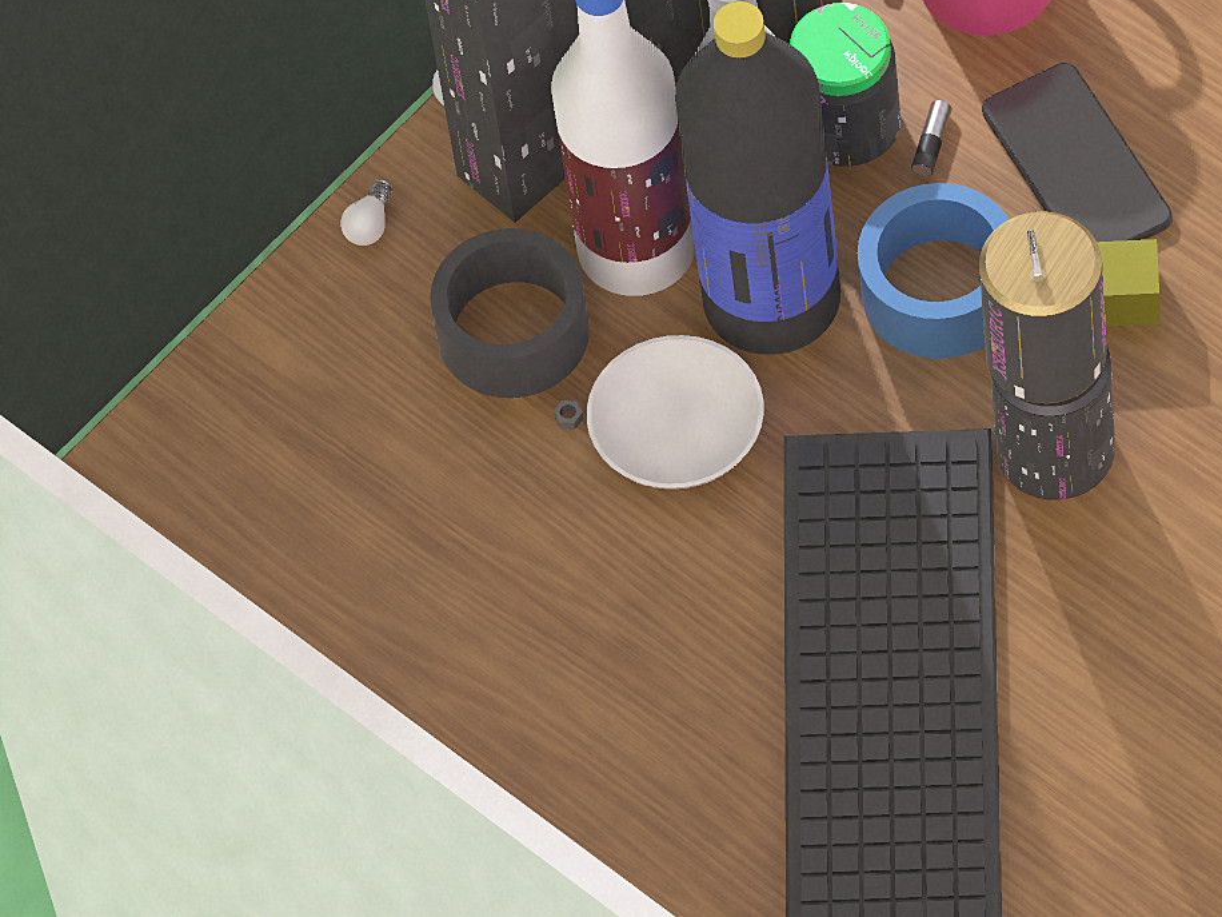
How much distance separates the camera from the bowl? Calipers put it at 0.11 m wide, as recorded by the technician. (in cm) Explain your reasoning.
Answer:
Real size ≈ 11.0 cm (as stated)
Endpoints: (587, 412), (762, 412)
Size in the image = 762 - 587 = 175 px
Focal length ≈ 7770 px
Depth = focal length · real size / size in the image = 7770 · 11.0 / 175 = 488.4 cm
